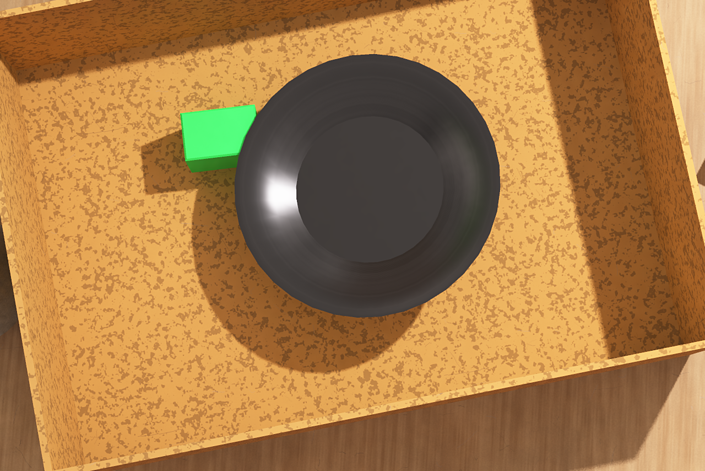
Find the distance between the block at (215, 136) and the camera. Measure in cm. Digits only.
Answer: 100.2
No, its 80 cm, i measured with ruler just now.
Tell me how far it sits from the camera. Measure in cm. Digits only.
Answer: 80
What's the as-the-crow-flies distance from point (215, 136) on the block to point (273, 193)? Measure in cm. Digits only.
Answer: 3.9
